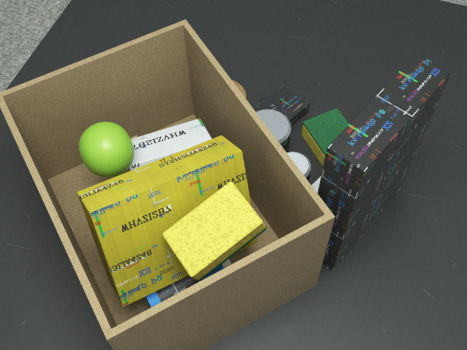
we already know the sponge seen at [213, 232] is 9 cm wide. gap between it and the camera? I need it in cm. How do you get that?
Actual span ≈ 9.0 cm (your figure)
Edges: (195, 208), (231, 255)
Apparent span = √((231 - 195)² + (255 - 208)²) = 59 px
Focal length ≈ 580 px
Depth = focal length × actual span / apparent span = 580 × 9.0 / 59 = 88.5 cm
